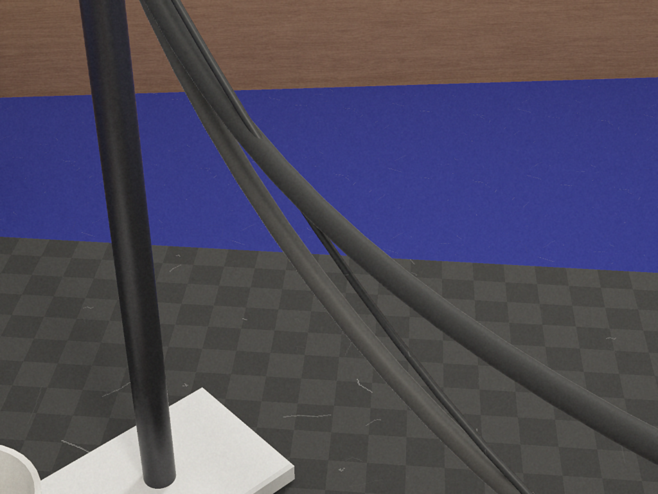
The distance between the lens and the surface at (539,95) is 301.5 centimeters.
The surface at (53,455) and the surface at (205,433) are 9.4 centimeters apart.
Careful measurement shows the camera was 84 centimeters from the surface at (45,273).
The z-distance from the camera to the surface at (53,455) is 68.3 centimeters.
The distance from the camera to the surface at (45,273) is 84 centimeters.
